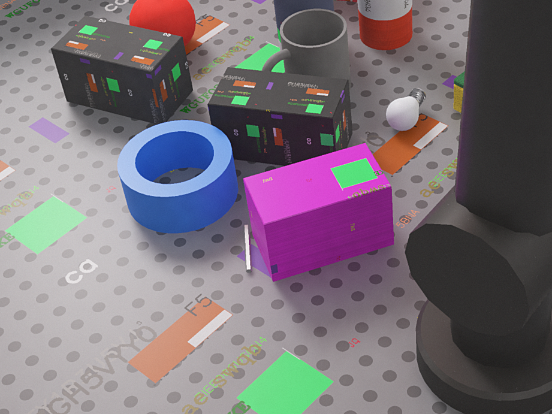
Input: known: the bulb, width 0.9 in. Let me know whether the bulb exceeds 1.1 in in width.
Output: no
